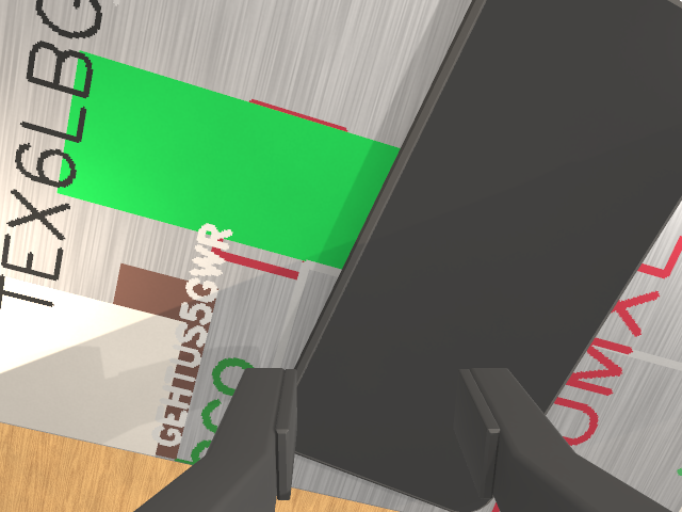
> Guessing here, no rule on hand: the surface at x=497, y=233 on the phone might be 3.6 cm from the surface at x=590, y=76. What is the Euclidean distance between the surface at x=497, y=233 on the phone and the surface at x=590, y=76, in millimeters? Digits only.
43
